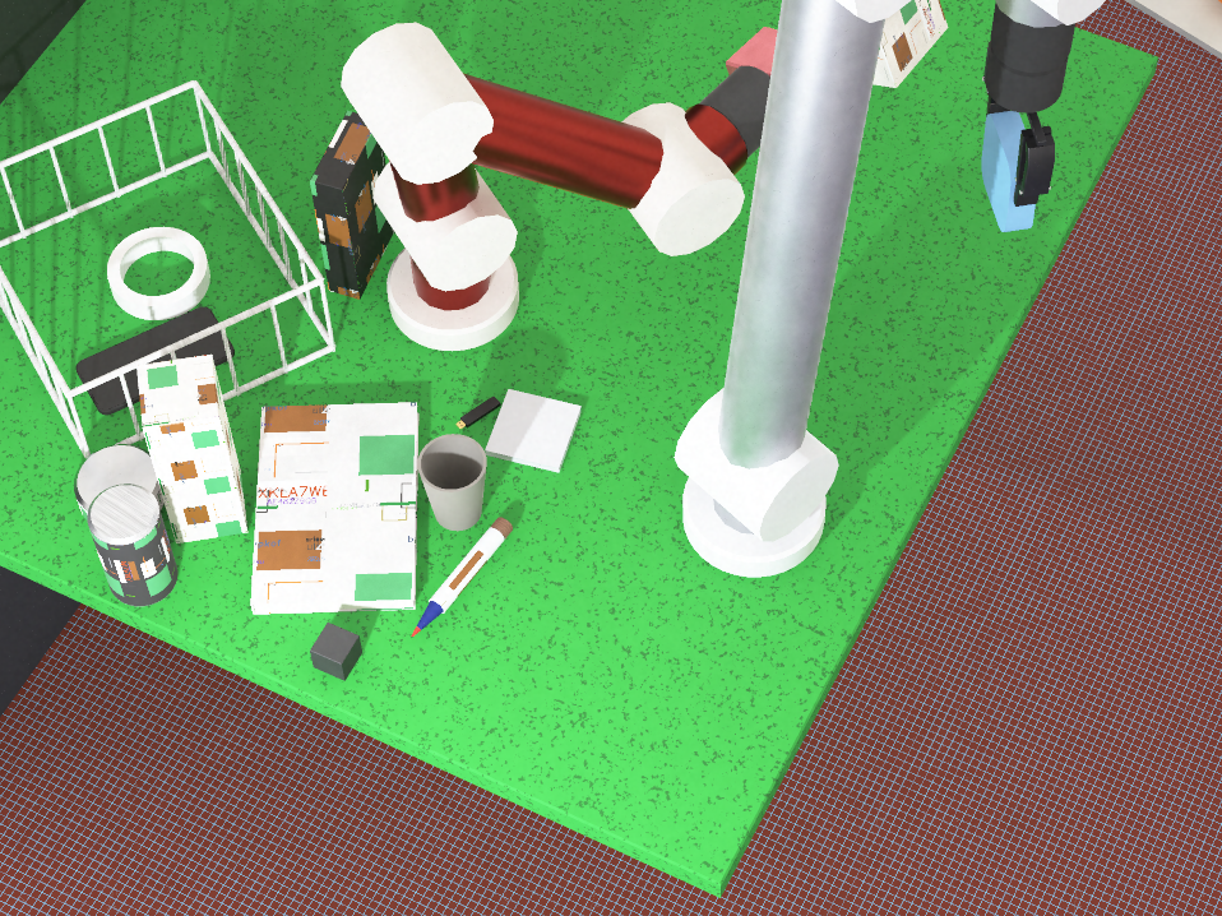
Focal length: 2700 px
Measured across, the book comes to 15 cm.
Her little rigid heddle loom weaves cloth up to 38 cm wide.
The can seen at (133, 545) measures 6 cm across.
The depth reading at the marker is 257 cm.
